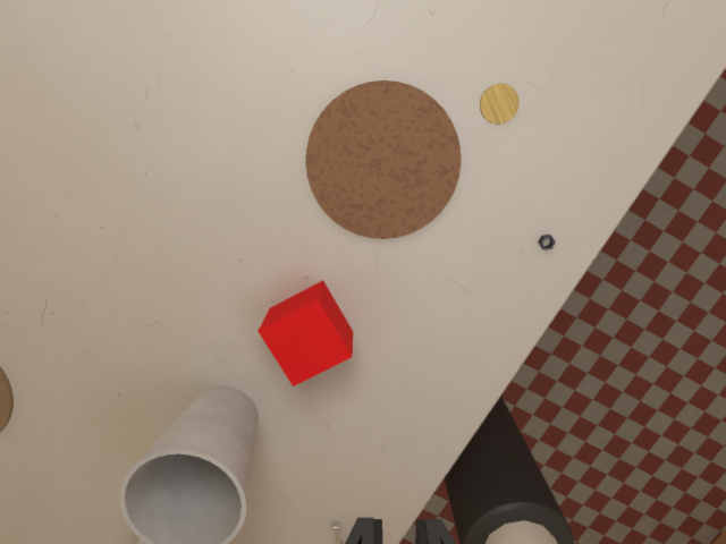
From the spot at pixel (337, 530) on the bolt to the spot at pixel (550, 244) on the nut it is 28.3 cm.
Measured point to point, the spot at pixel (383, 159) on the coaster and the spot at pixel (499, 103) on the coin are 8.4 cm apart.
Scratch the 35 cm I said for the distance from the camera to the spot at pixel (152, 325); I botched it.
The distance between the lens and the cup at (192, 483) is 36.7 cm.
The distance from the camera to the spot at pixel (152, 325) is 38.4 cm.
